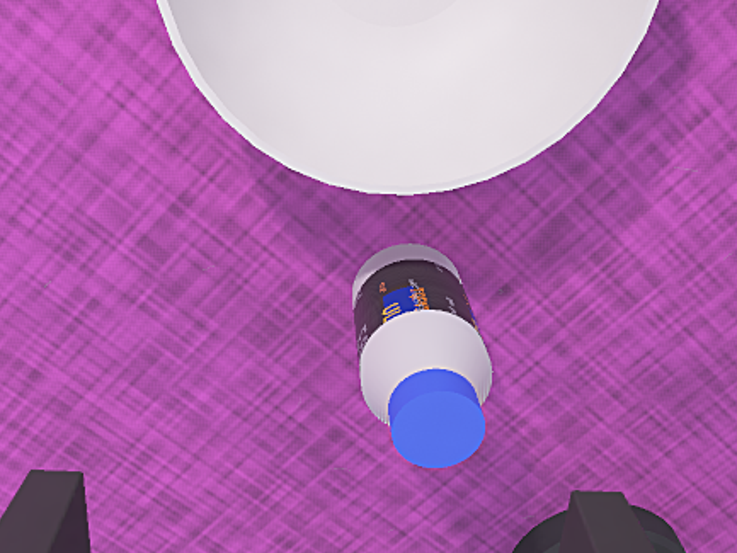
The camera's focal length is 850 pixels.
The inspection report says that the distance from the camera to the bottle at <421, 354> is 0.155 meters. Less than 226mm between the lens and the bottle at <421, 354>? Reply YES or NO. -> YES
